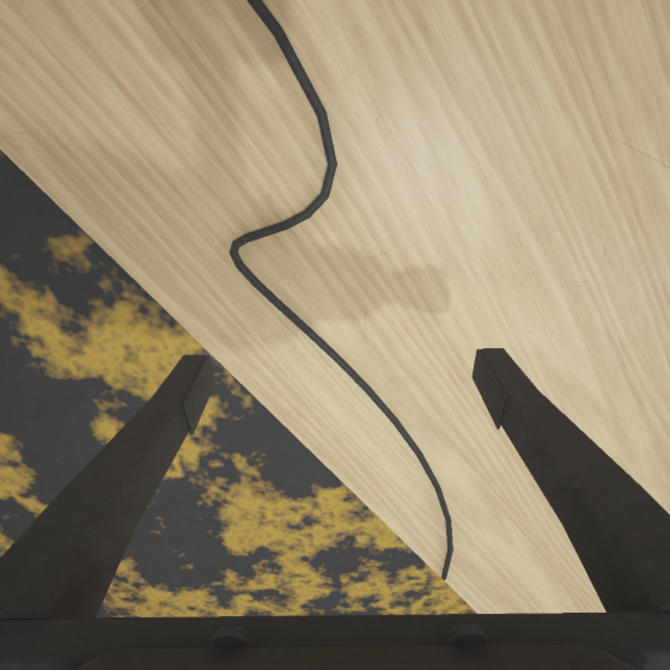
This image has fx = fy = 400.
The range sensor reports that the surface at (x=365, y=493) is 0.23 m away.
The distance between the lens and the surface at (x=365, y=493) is 0.23 m.
